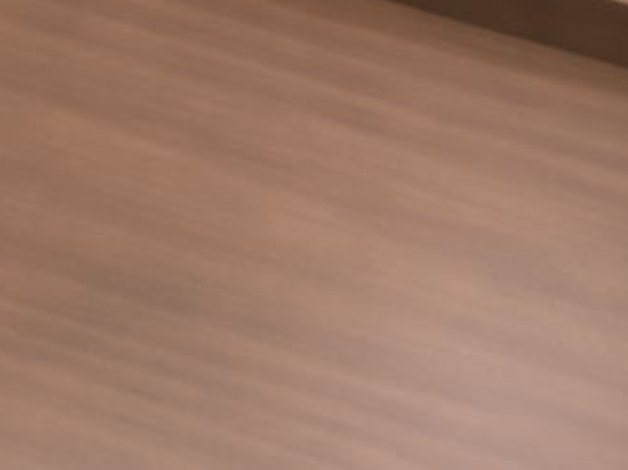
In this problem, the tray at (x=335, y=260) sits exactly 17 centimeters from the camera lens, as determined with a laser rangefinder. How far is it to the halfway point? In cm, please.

8.5 centimeters

